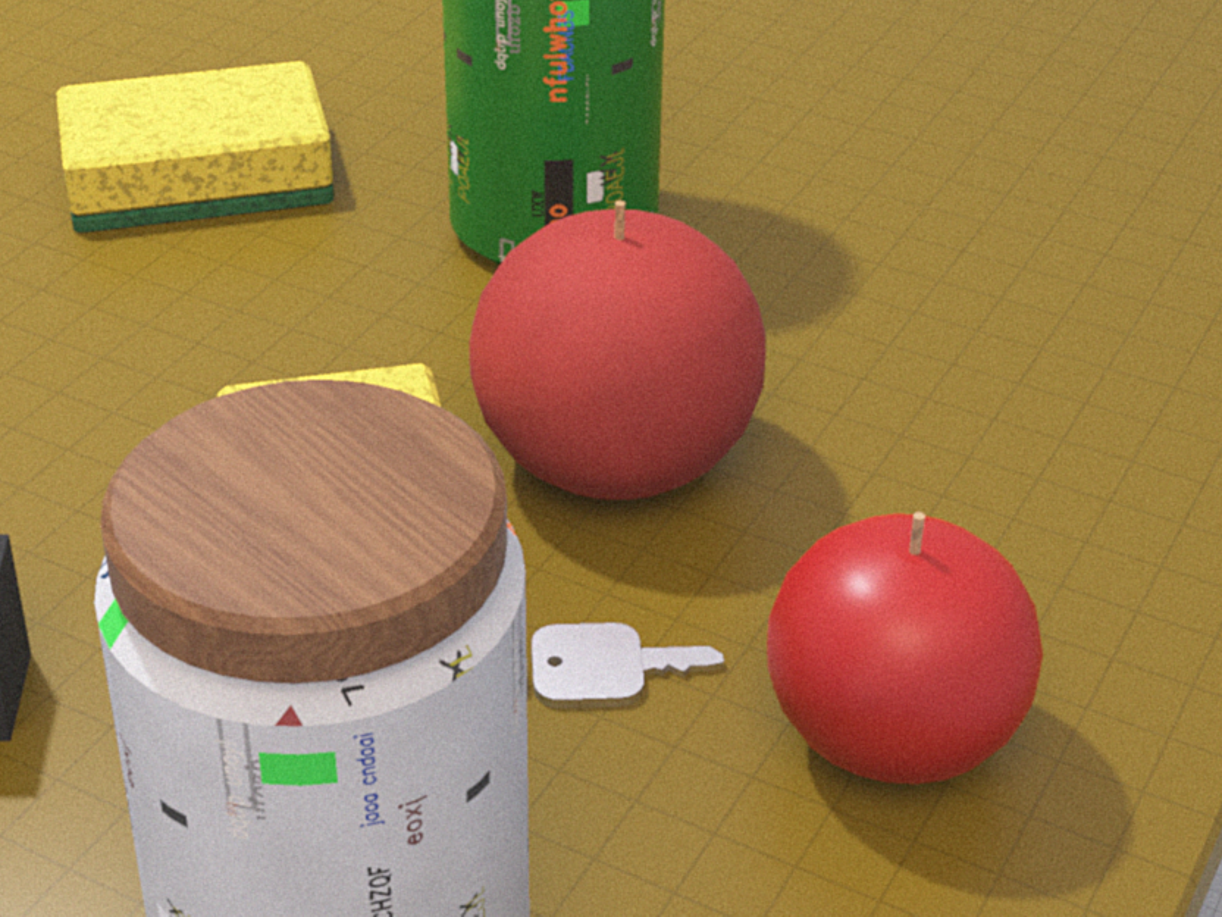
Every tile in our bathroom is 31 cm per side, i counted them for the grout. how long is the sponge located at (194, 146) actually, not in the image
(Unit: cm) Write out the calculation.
Depth ≈ 70.1 cm
Edge pixels: (64, 161), (327, 130)
Apparent span = √((327 - 64)² + (161 - 130)²) = 265 px
Focal length ≈ 2190 px
Physical span = depth · apparent span / focal length = 70.1 · 265 / 2190 = 8.5 cm
